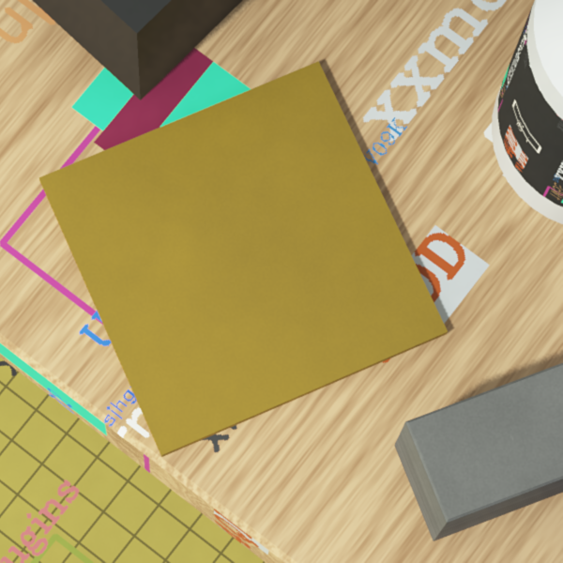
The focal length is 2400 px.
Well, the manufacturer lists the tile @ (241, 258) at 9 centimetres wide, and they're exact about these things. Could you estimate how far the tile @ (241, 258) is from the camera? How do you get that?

True size = 9.0 cm (your figure)
Edge pixels: (100, 317), (382, 195)
Apparent size = √((382 − 100)² + (317 − 195)²) = 307 px
Distance from the camera = focal length × true size ÷ apparent size = 2400 × 9.0 ÷ 307 = 70.4 cm
